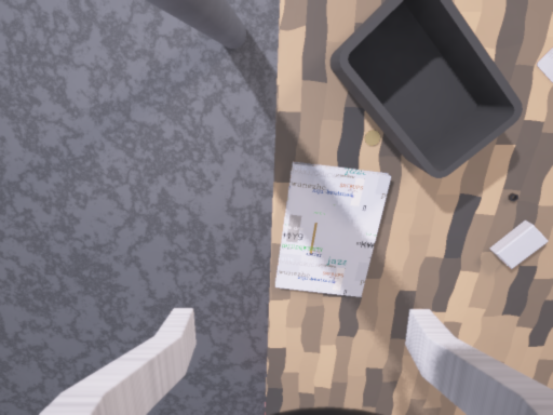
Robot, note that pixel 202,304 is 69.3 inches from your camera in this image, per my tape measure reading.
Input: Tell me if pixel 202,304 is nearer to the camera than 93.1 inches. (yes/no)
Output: yes
